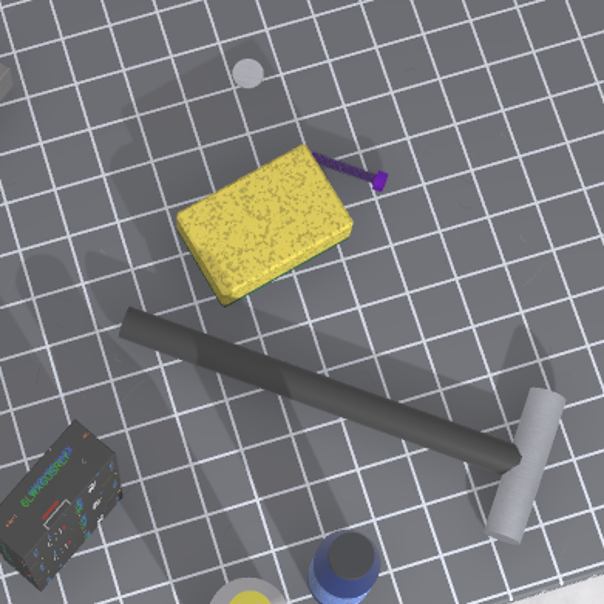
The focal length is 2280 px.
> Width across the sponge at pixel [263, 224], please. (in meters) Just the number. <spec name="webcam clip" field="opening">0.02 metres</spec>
0.08
